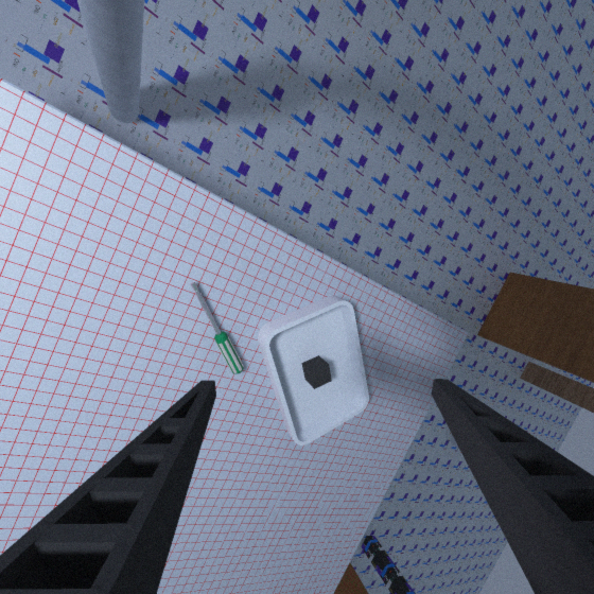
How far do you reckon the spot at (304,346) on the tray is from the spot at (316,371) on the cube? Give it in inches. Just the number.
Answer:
1.6
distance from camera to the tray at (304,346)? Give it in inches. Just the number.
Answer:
19.1
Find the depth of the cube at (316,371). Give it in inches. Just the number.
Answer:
18.4
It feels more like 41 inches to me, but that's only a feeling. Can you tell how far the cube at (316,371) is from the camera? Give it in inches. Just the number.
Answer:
18.4
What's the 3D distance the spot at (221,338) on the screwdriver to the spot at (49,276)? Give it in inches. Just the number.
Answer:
7.5
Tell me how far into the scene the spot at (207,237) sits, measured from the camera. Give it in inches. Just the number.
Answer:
15.1
